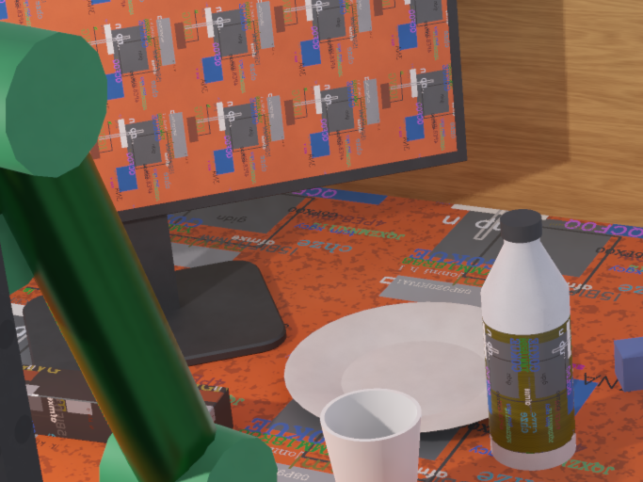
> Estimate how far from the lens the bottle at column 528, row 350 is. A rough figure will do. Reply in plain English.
About 146 cm.
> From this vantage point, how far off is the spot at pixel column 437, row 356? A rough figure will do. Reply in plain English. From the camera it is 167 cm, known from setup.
167 cm, going by the figure you gave.
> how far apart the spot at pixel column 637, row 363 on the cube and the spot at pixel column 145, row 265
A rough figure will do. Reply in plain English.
44 cm
